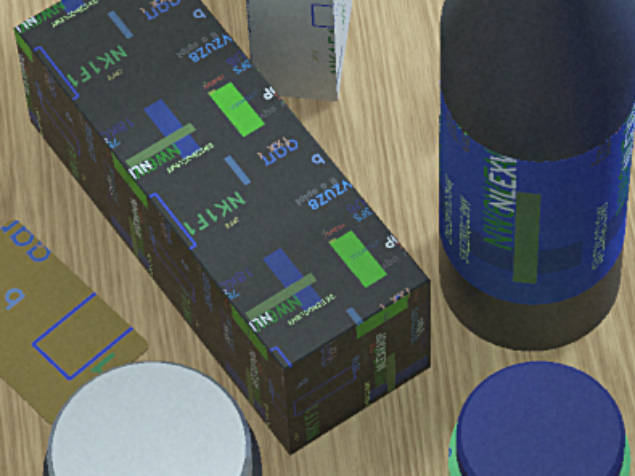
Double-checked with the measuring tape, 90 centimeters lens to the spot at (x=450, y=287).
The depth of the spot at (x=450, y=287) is 90 centimeters.
